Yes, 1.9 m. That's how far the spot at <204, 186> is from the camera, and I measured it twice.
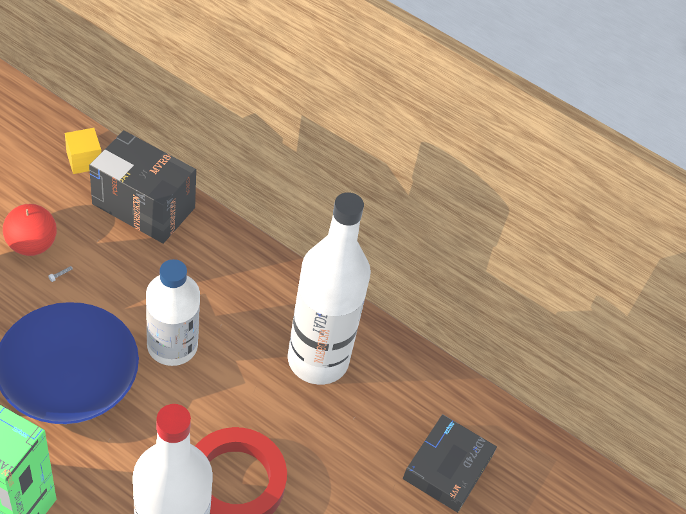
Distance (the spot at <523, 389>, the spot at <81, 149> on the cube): 0.72 m
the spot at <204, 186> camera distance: 1.9 m
